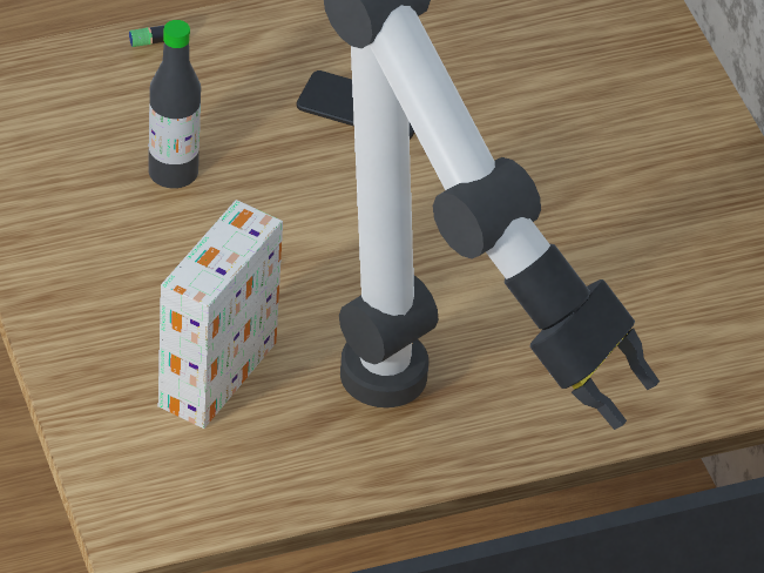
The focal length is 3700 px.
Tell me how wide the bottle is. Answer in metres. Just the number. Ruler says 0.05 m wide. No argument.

0.05

